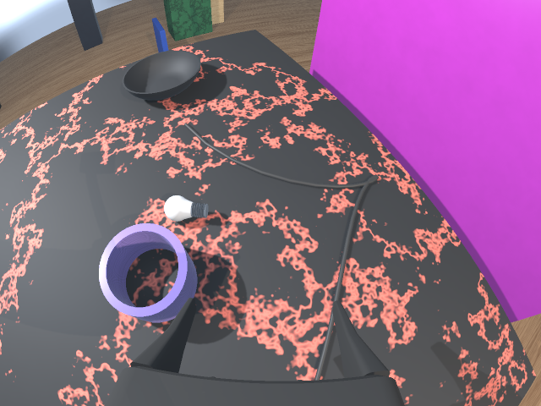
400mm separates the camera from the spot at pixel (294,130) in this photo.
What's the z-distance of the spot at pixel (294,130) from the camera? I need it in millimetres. 400
